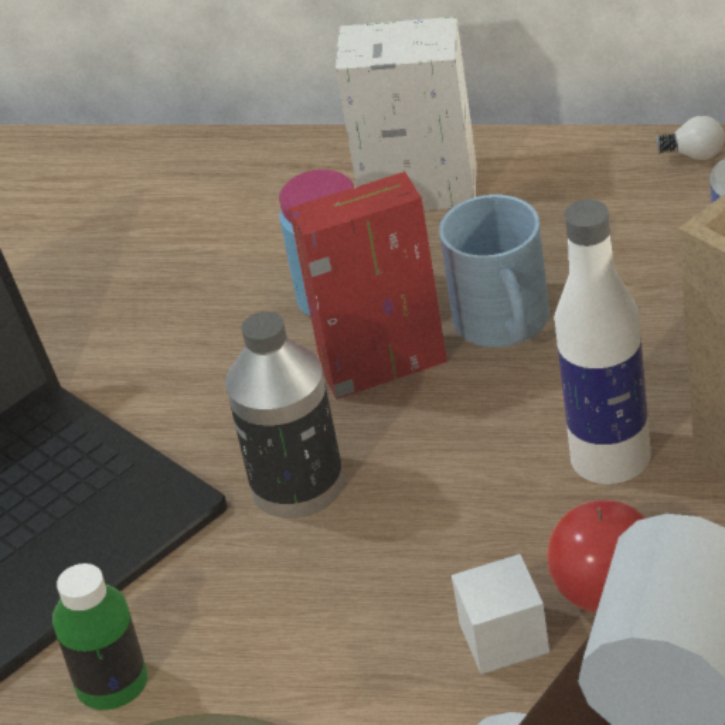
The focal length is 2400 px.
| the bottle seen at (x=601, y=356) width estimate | 0.06 m |
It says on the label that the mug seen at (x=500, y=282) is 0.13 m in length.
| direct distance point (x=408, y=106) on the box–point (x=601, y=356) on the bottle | 0.41 m |
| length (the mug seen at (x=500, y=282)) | 0.13 m |
